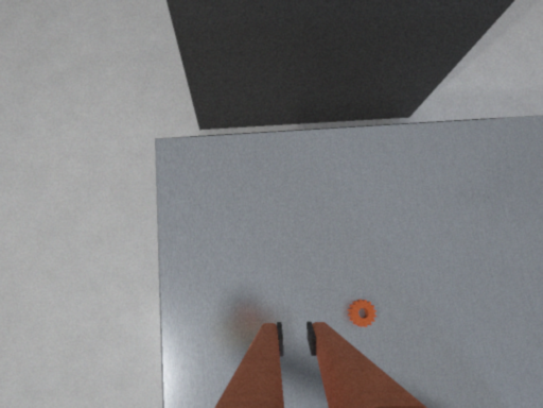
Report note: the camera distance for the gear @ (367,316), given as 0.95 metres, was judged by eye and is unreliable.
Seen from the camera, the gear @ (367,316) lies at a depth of 0.372 metres.
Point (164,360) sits 0.36 metres from the camera.
